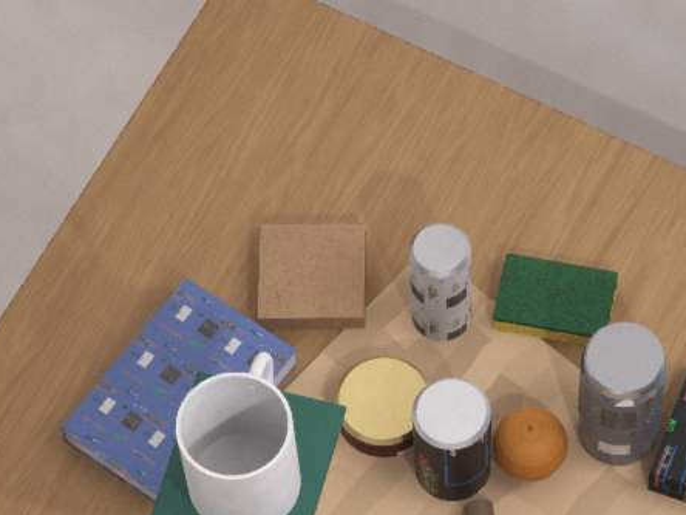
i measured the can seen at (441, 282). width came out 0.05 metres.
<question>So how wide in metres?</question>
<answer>0.05</answer>
